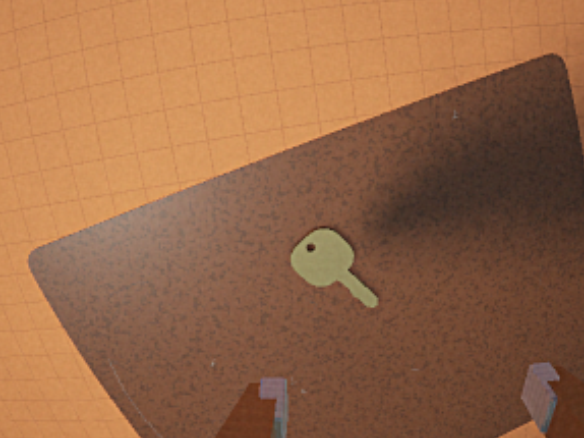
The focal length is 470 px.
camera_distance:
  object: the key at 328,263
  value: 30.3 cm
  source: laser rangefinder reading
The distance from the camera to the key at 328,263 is 30.3 cm.
